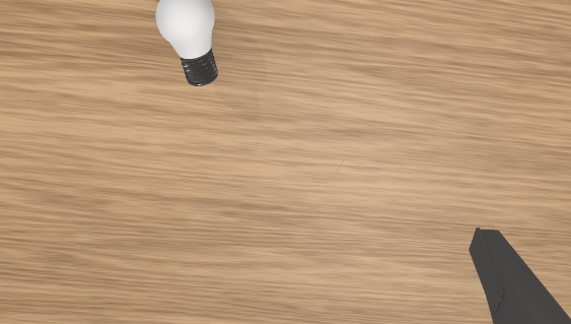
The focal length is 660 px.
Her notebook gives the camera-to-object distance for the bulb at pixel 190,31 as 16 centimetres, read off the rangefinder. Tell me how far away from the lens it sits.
The depth of the bulb at pixel 190,31 is 16 centimetres.
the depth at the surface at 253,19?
The camera depth at the surface at 253,19 is 18 centimetres.
